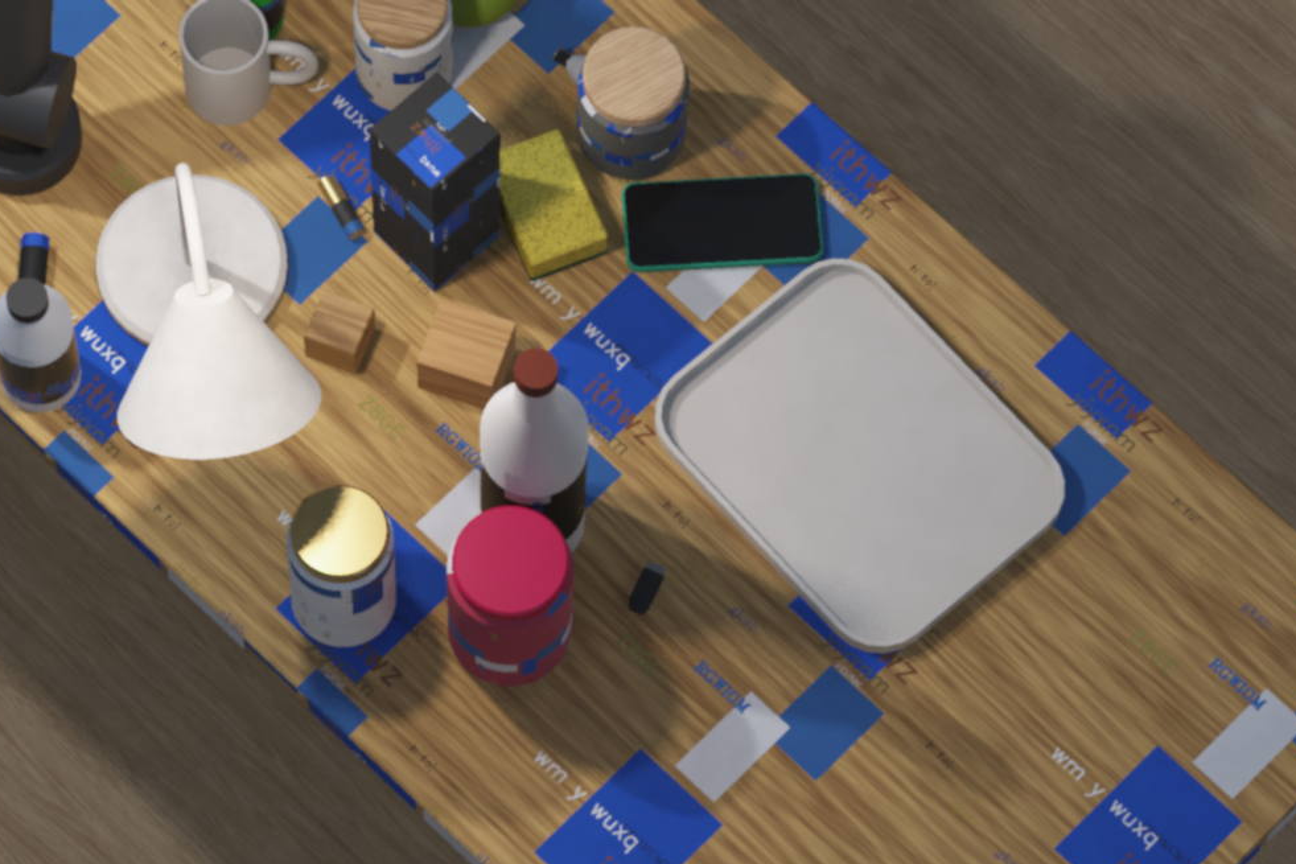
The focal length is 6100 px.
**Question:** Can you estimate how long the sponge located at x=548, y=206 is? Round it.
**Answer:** 0.1 meters

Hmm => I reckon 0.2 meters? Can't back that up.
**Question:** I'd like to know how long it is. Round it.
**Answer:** 0.1 meters

